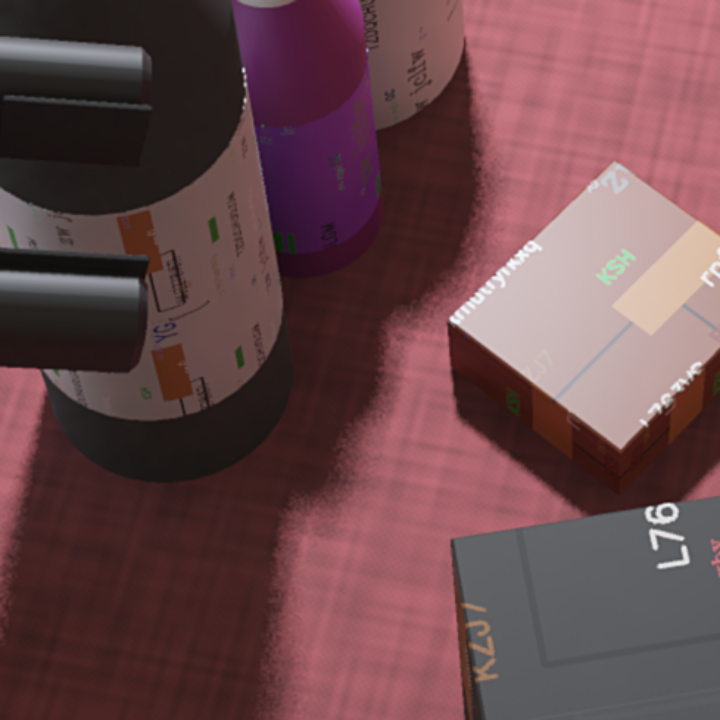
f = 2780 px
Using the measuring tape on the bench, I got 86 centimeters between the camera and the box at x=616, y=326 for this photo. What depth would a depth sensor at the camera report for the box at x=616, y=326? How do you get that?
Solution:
Depth = 86.0 cm (from the question)
So the depth is 86.0 cm.
